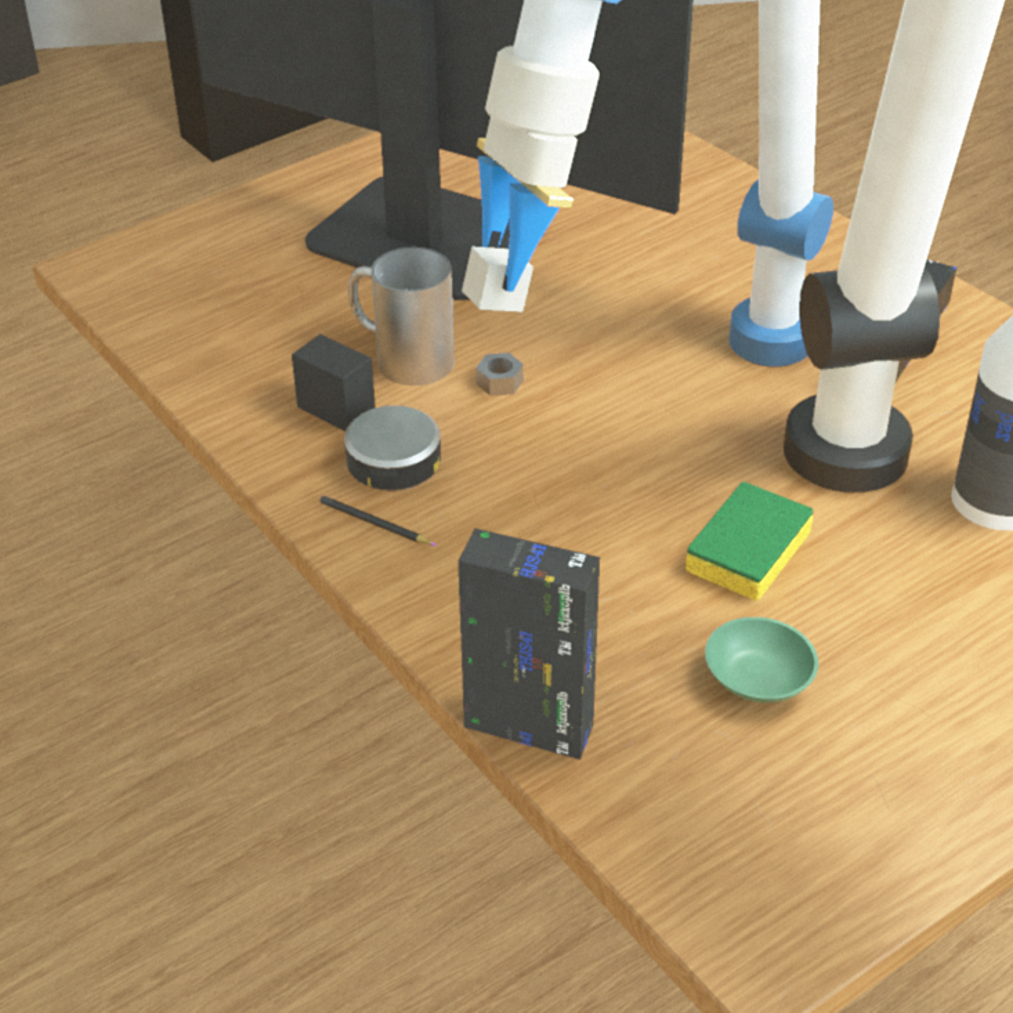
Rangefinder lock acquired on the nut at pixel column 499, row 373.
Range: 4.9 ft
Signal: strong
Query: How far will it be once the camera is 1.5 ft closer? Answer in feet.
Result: 3.4 ft
